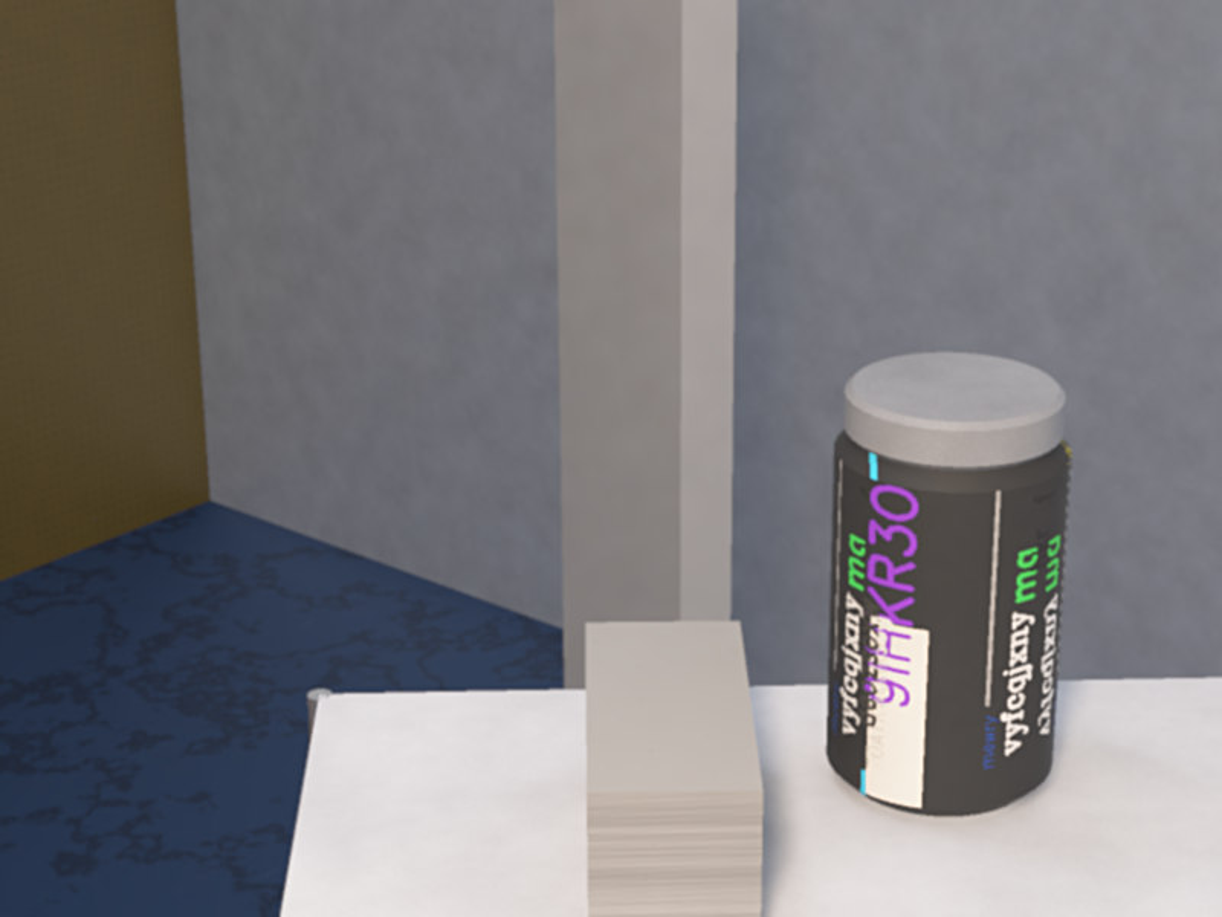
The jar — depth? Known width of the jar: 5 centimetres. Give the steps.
Physical size: about 5.0 cm (your figure)
Endpoints: (832, 578), (1062, 590)
Size in pixels = sqrt((1062 - 832)^2 + (590 - 578)^2) = 230 px
Focal length: about 2570 px
Depth = focal length * physical size / size in pixels = 2570 * 5.0 / 230 = 55.9 cm
